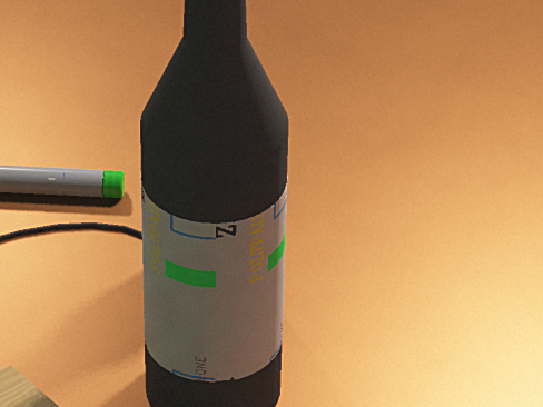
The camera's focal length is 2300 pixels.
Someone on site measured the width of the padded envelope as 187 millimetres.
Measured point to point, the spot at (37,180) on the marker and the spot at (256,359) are 242 millimetres apart.
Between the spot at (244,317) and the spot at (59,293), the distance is 177 millimetres.
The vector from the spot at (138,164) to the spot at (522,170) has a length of 242 millimetres.
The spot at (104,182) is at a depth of 1411 millimetres.
